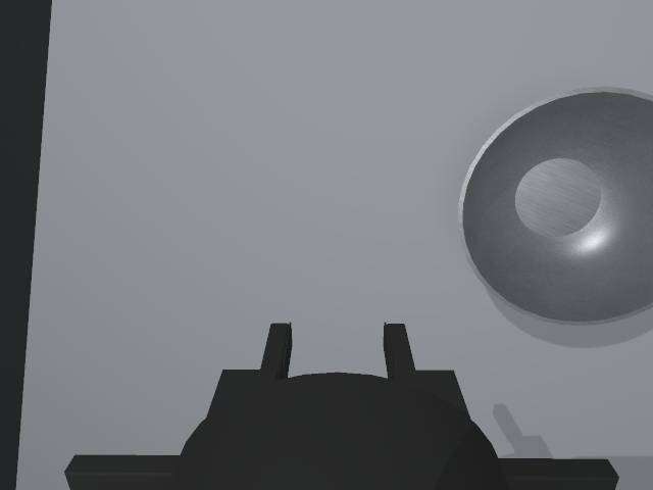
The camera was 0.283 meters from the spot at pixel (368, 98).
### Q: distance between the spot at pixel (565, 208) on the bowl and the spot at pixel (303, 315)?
0.181 meters

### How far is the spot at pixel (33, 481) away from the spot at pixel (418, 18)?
0.506 meters

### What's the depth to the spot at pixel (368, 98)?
0.283 meters

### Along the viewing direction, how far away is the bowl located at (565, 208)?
0.272 meters

